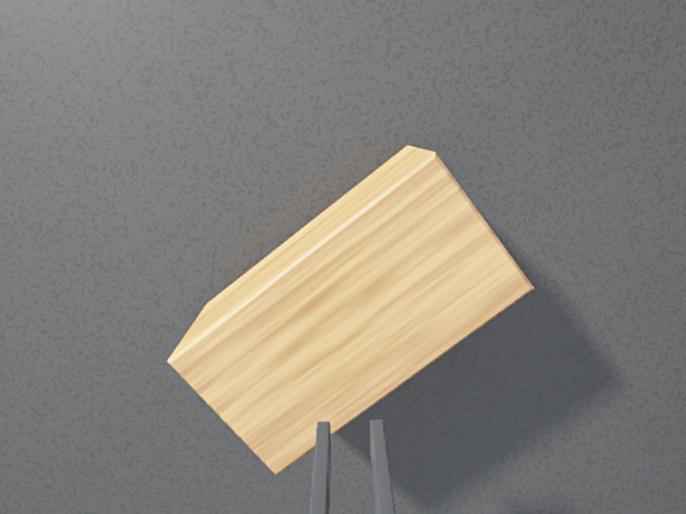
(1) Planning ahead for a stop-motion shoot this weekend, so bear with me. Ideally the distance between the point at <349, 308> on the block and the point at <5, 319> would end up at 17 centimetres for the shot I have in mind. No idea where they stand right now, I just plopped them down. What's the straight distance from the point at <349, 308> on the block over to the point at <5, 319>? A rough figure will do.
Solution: 15 centimetres
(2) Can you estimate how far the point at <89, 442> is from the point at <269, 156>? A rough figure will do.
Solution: 15 centimetres
